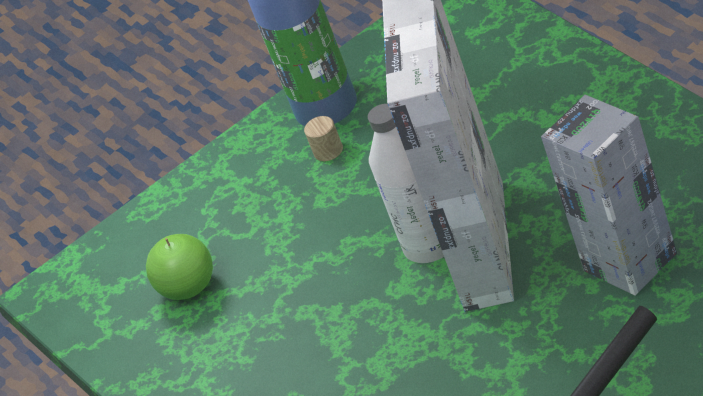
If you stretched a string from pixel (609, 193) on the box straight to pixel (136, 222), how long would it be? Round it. 64 cm.
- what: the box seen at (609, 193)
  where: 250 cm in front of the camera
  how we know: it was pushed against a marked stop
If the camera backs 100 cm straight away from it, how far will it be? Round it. 350 cm.
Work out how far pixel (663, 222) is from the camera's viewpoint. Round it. 258 cm.
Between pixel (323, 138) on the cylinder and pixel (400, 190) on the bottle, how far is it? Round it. 24 cm.
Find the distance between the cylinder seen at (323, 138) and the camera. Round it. 285 cm.
